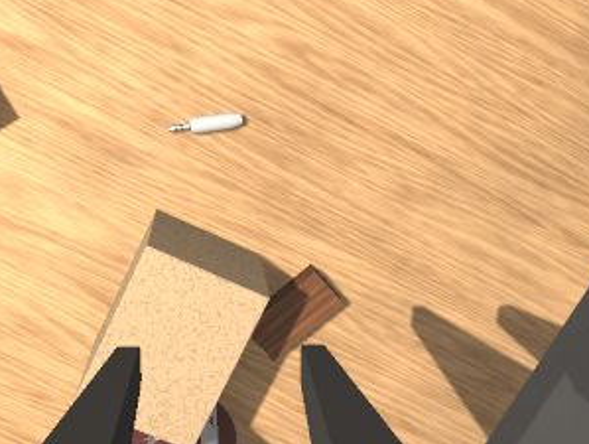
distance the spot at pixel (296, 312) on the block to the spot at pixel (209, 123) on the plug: 13.1 cm
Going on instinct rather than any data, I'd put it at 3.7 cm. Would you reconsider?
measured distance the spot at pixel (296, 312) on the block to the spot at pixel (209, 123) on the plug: 13.1 cm
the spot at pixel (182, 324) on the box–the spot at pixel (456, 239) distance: 19 cm
